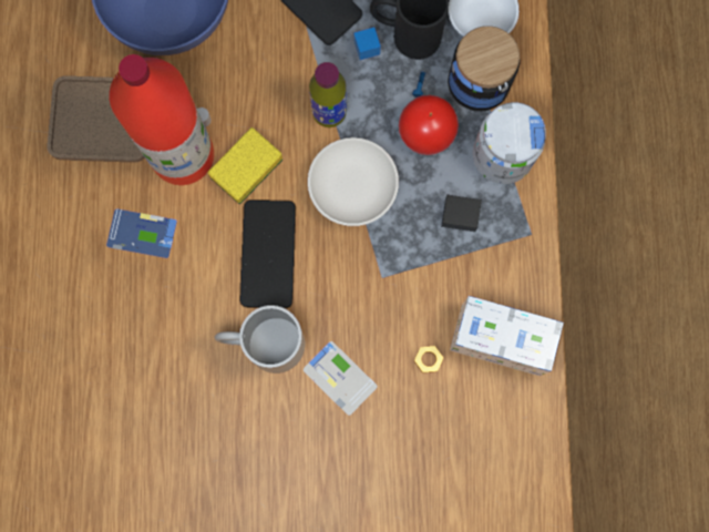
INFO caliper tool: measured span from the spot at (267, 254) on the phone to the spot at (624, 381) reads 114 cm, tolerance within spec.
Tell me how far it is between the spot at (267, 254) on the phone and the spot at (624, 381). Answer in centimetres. 114 cm
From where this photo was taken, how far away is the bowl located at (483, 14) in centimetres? about 139 cm
